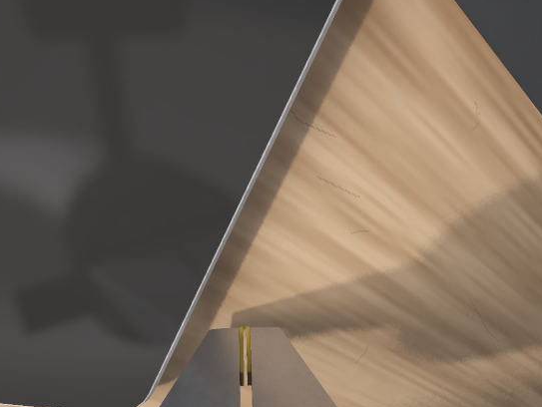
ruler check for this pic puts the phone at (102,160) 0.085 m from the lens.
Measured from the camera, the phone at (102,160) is 0.085 m away.
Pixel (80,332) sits 0.099 m from the camera.
